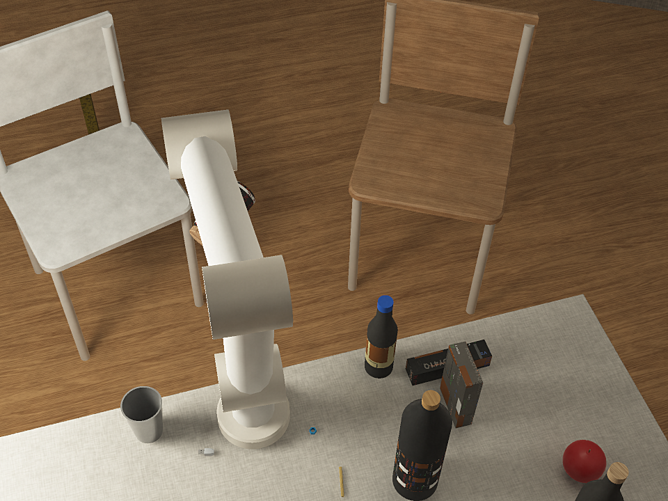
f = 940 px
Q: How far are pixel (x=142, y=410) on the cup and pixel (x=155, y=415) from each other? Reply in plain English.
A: Around 0.1 m, point to point.
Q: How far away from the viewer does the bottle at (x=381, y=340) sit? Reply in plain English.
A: About 1.84 m.
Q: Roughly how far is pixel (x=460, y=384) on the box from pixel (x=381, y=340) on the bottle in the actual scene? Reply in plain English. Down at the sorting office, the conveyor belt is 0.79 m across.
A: ~0.18 m
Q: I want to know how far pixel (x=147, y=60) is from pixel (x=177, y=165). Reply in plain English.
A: It's about 2.18 m.
